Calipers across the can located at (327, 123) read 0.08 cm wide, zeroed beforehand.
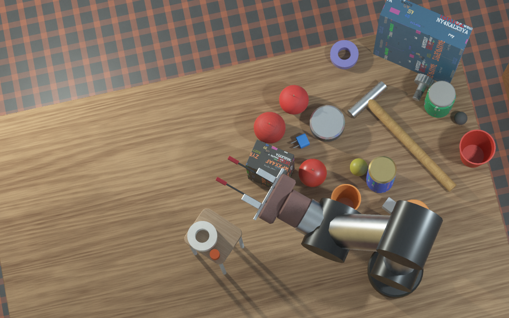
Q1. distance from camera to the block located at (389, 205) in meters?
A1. about 3.13 m

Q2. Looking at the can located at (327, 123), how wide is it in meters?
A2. Roughly 0.08 m. The 0.08 cm figure must have the wrong number or unit.

